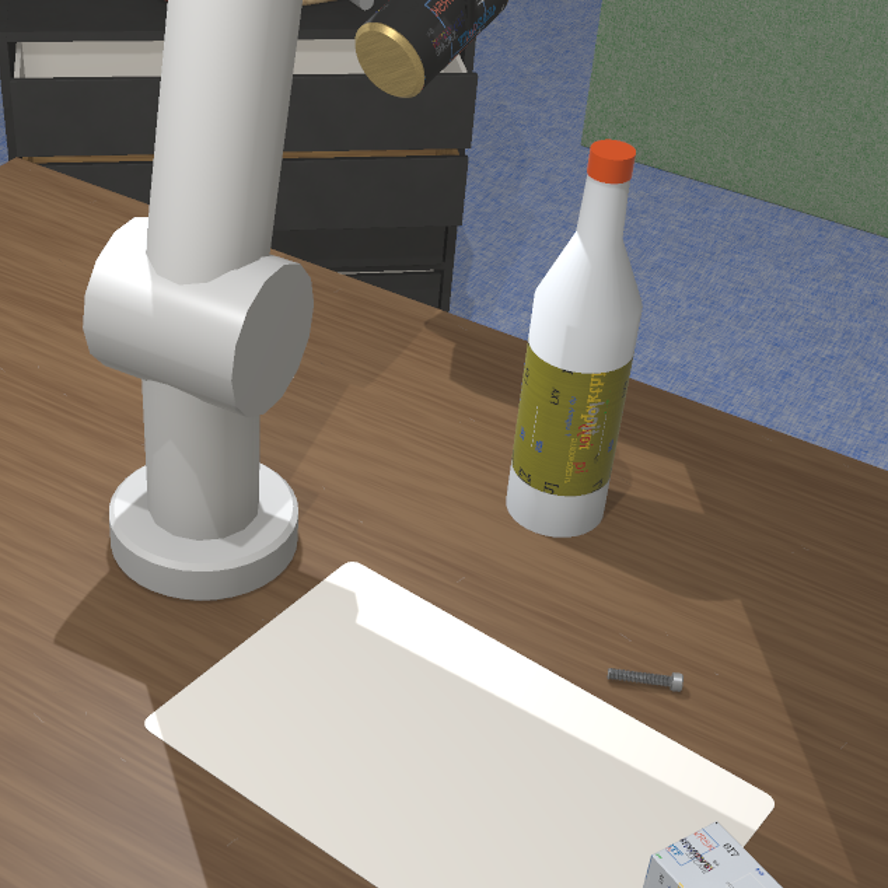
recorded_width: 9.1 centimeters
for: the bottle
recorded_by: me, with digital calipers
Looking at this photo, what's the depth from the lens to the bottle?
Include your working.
Real size ≈ 9.1 cm (as stated)
Opposite edges: (529, 328), (634, 347)
Apparent size = √((634 − 529)² + (347 − 328)²) = 107 px
Focal length ≈ 1550 px
Depth = focal length × real size / apparent size = 1550 × 9.1 / 107 = 131.8 cm
